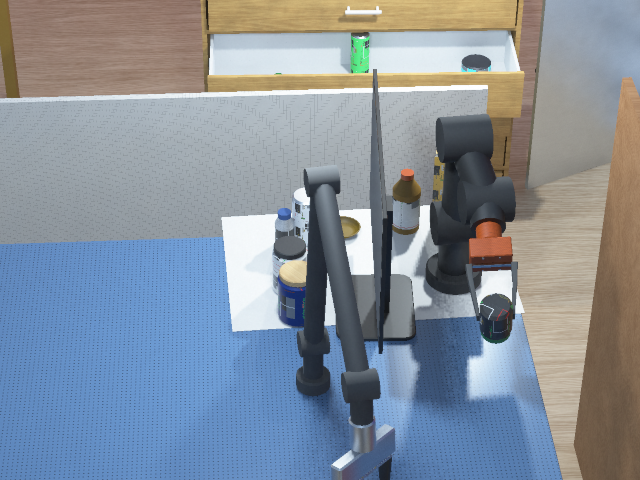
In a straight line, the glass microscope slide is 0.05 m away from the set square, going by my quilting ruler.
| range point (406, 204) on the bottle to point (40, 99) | 0.92 m |
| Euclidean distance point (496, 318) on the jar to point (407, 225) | 0.61 m |
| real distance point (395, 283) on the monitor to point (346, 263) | 0.74 m |
